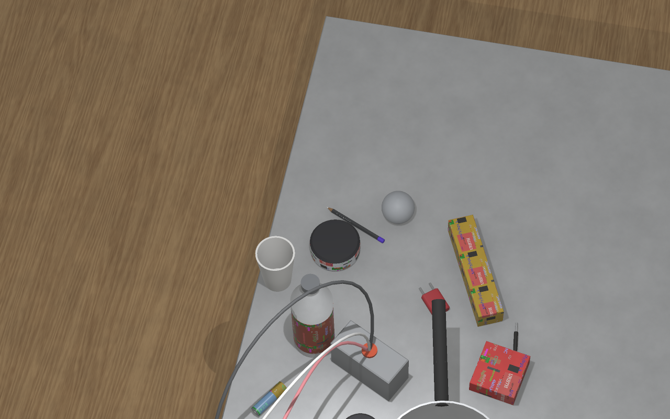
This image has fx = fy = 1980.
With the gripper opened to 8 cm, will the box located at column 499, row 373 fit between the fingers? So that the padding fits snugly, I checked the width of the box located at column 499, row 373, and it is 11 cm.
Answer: no
